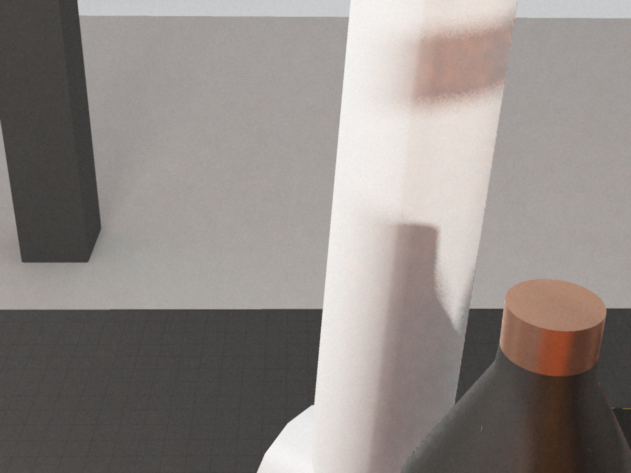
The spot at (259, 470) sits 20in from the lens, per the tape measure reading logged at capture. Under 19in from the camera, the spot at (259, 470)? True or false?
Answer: False.
